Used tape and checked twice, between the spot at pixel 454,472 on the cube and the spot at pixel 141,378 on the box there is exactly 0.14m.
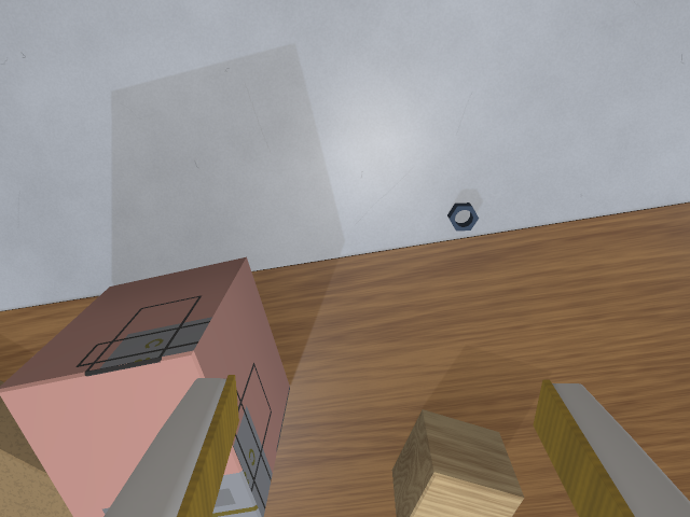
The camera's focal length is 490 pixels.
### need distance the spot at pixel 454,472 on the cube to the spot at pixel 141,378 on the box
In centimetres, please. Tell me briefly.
I get 14 centimeters.

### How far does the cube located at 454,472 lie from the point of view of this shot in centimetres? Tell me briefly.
The depth is 21.5 centimeters.

